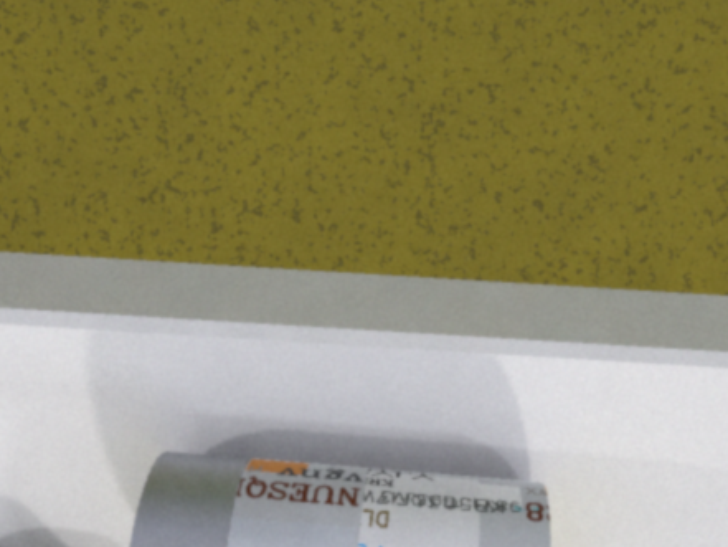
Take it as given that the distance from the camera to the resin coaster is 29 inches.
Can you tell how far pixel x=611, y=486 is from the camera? 7 inches
